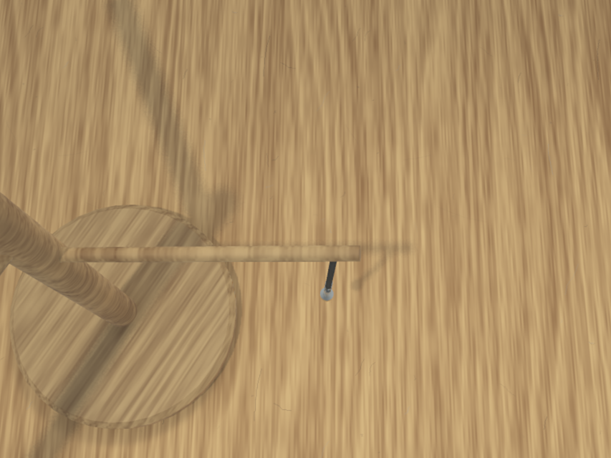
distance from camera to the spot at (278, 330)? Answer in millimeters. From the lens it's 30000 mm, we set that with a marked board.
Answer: It looks closer to 385 mm, so I'd double-check that 30000 mm.
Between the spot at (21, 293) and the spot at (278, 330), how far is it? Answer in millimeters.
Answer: Straight line: 133 mm.
